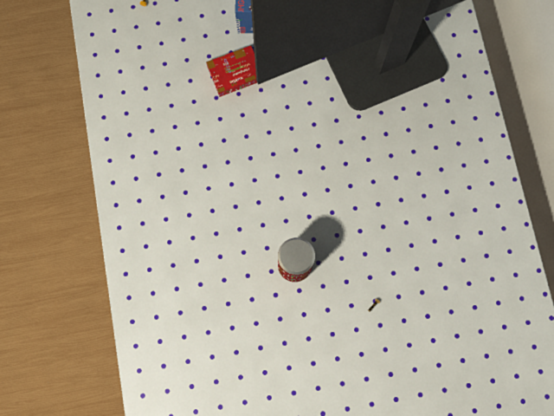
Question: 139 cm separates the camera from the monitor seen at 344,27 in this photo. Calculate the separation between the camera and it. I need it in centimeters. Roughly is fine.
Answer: 139 cm.

